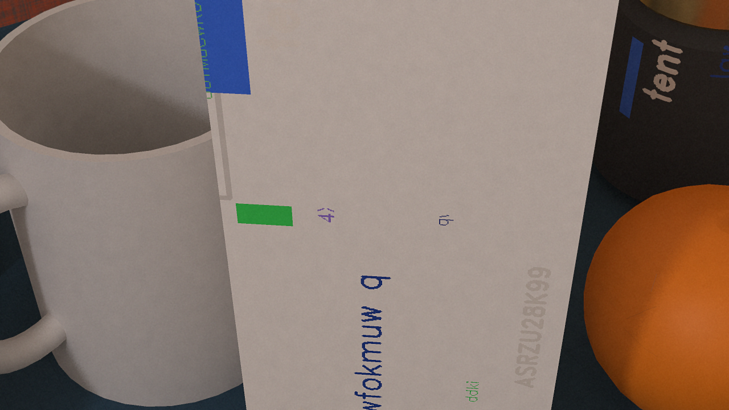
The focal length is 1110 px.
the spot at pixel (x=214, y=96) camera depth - 21.4 centimeters.
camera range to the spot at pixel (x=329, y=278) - 24.4 centimeters.
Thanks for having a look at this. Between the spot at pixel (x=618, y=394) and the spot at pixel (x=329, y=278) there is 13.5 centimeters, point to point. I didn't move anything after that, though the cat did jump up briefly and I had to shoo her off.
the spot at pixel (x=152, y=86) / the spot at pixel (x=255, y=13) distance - 16.2 centimeters.
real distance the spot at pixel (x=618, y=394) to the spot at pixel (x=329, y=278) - 13.5 centimeters.
